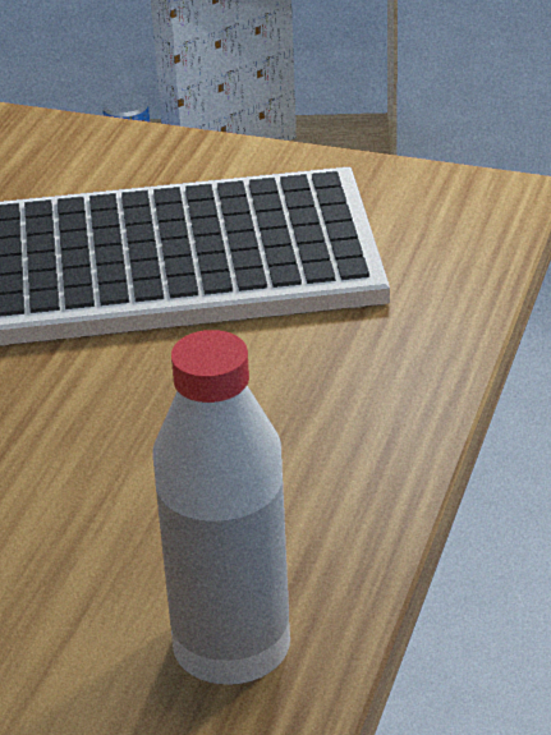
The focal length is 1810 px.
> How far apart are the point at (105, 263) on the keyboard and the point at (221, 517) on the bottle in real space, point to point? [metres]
0.327 m
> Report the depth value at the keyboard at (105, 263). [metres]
1.02 m
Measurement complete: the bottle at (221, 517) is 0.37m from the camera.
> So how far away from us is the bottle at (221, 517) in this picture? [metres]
0.37 m
